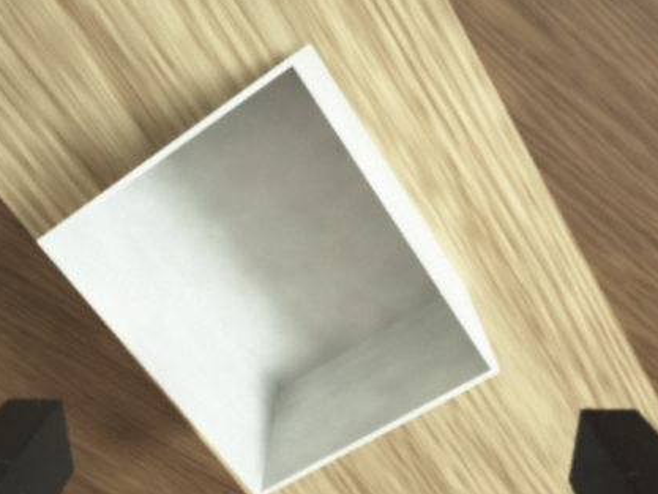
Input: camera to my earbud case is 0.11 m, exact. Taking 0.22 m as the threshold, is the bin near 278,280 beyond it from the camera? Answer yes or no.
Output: Yes
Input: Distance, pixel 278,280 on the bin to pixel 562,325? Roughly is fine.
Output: 0.14 m
